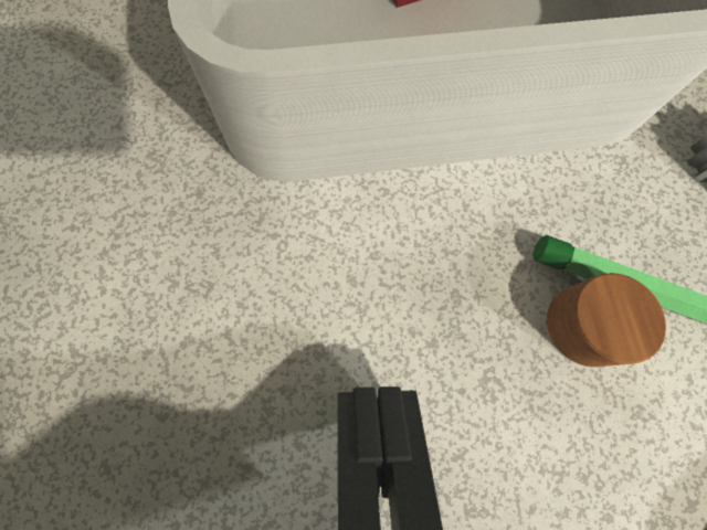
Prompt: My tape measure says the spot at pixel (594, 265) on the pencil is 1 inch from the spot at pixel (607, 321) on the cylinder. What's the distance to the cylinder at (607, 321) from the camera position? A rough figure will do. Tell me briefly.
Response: The depth is 5 inches.

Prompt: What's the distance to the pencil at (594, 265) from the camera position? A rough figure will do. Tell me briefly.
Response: Depth: 6 inches.

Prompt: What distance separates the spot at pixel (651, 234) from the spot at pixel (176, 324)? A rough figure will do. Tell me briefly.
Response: It comes to 7 inches.

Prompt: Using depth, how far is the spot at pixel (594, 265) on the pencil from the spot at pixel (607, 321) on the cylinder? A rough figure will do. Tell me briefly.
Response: I get 1 inch.

